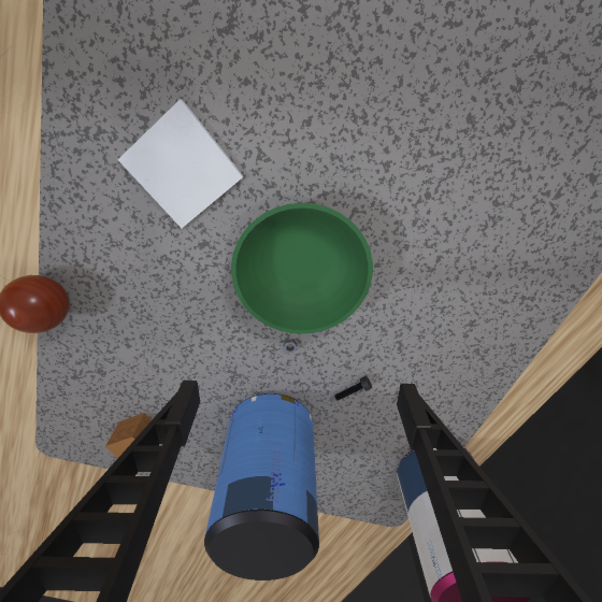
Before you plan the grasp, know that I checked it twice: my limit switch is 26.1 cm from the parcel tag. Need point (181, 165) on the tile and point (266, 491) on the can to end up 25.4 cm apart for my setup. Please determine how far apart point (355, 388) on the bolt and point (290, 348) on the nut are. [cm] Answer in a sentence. From point (355, 388) on the bolt to point (290, 348) on the nut it is 6.5 cm.
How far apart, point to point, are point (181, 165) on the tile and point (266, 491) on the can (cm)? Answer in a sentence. As the crow flies, point (181, 165) on the tile to point (266, 491) on the can is 20.9 cm.
